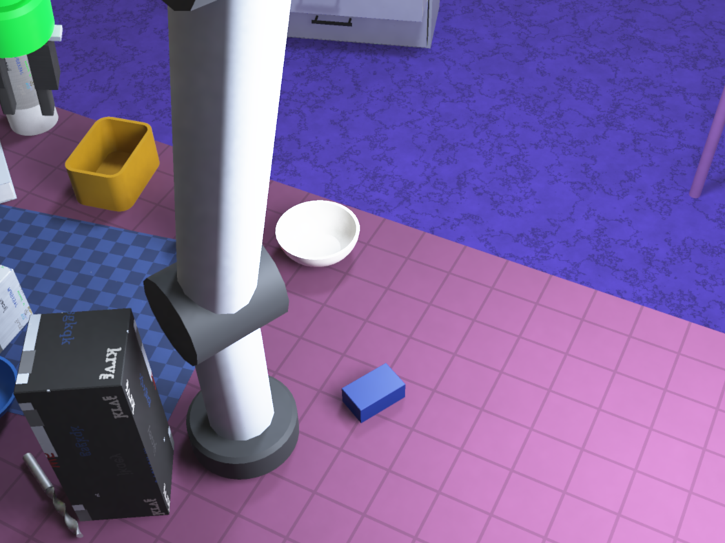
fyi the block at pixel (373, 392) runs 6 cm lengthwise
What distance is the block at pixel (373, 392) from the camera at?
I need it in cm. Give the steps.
Real span = 6.0 cm (given)
Edge pixels: (348, 407), (398, 377)
Apparent span = √((398 - 348)² + (407 - 377)²) = 58 px
Focal length ≈ 930 px
Distance = focal length × real span / apparent span = 930 × 6.0 / 58 = 96.2 cm
